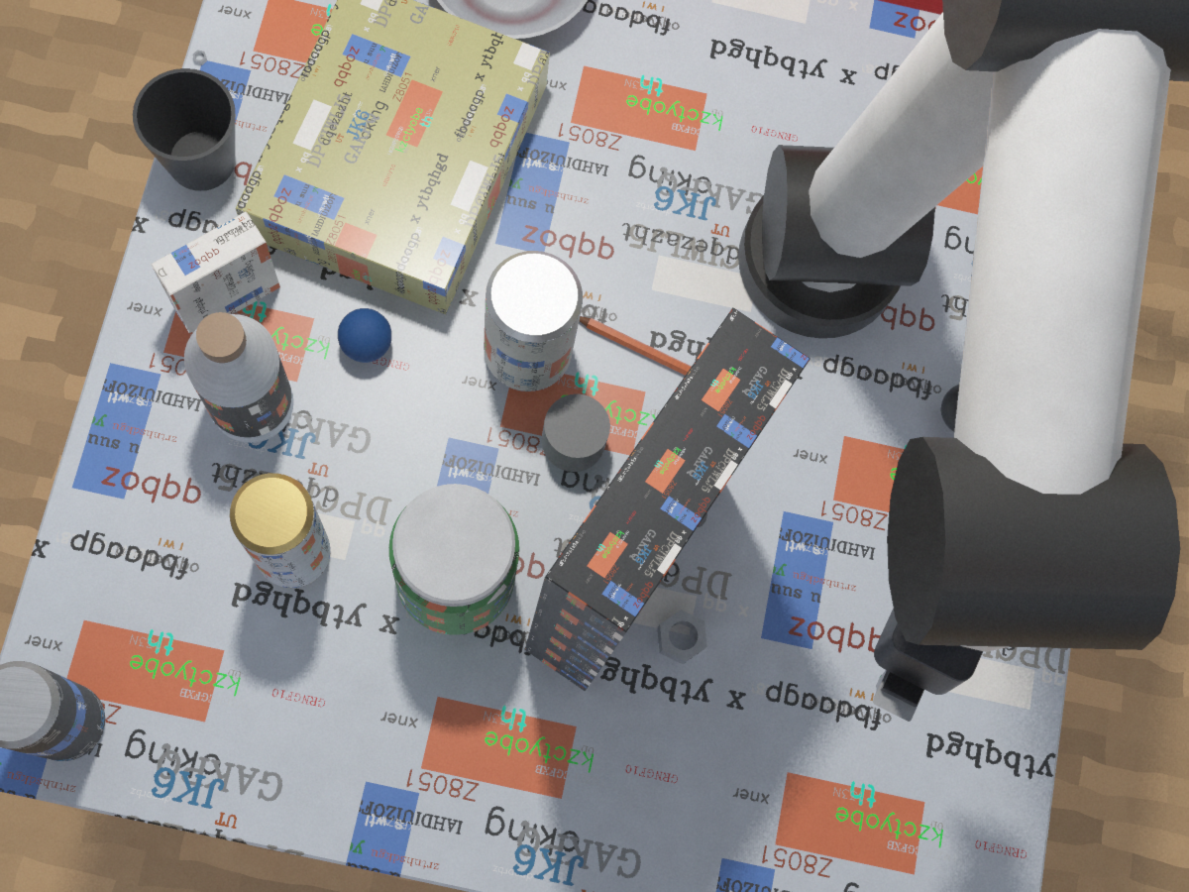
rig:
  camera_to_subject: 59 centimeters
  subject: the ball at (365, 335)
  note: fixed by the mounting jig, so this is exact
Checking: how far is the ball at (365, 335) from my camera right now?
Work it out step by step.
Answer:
Depth ≈ 59.0 cm (given)
Answer: 59.0 cm
